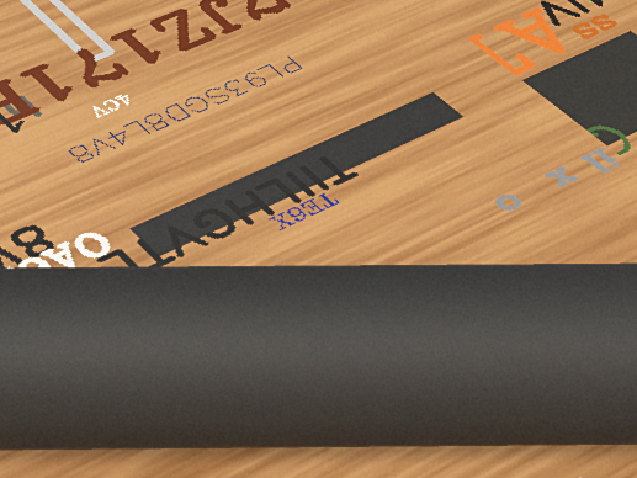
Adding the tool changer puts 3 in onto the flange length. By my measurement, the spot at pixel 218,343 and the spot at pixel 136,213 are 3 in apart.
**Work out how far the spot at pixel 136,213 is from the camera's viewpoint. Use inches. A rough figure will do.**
17 in

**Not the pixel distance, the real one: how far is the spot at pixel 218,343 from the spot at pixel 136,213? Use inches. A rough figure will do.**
3 in

